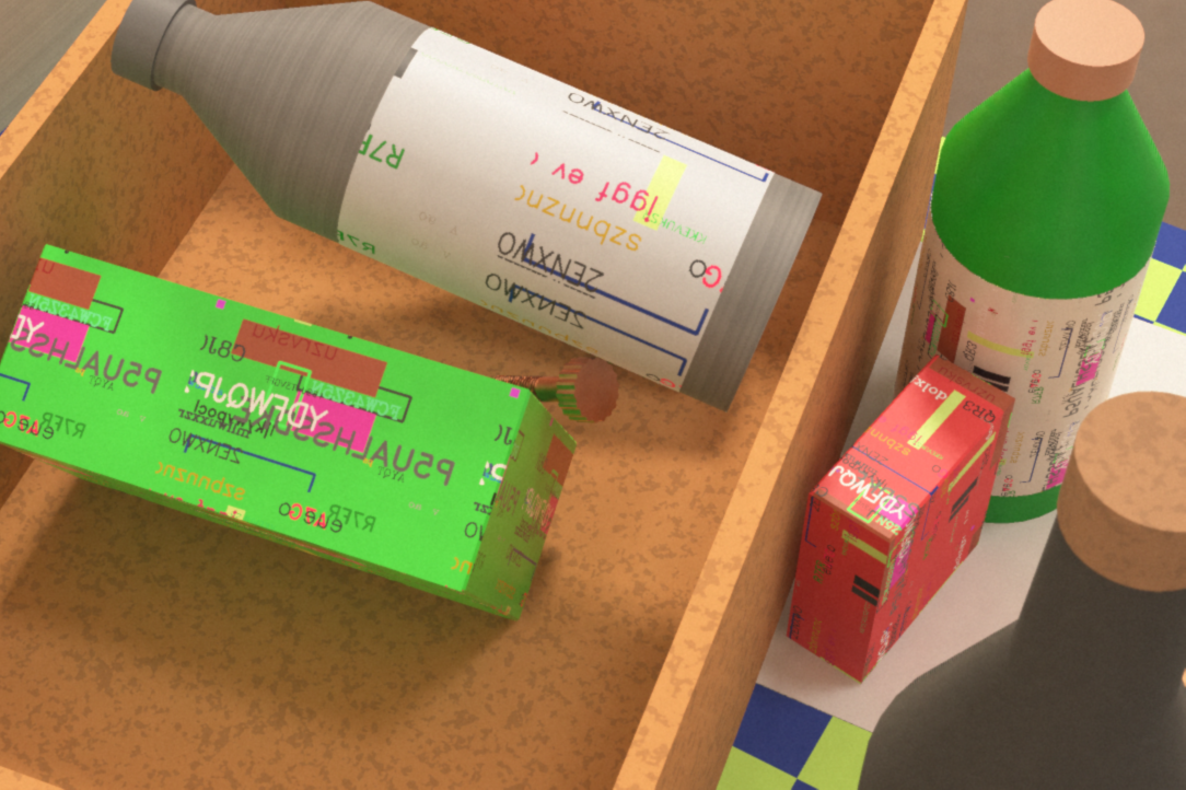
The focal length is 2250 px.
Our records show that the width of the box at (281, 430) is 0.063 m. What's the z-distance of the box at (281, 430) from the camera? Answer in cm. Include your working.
True size ≈ 6.3 cm, as given
Endpoints: (245, 531), (312, 325)
Size in the image = √((312 − 245)² + (531 − 325)²) = 217 px
Depth = focal length × true size ÷ size in the image = 2250 × 6.3 ÷ 217 = 65.3 cm
